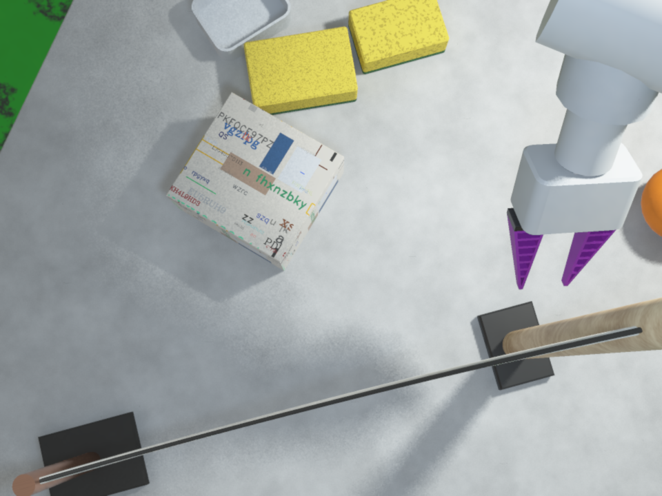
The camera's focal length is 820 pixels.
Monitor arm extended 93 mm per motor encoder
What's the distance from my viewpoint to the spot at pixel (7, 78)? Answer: 1599 mm
